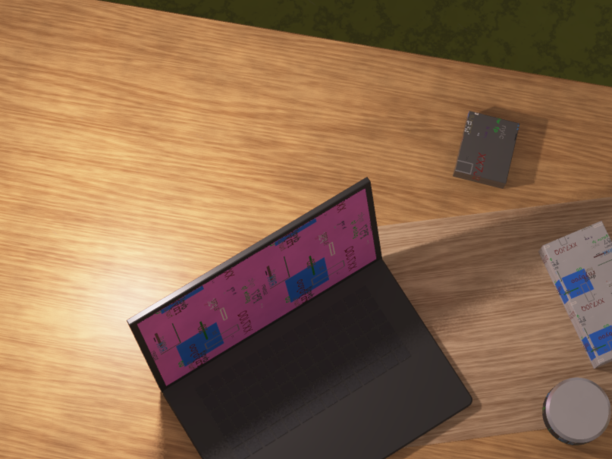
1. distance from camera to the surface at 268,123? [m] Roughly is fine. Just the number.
2.3
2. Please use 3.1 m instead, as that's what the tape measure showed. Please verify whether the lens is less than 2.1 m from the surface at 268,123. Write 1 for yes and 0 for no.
0
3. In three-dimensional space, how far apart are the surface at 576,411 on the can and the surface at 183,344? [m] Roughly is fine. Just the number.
0.7
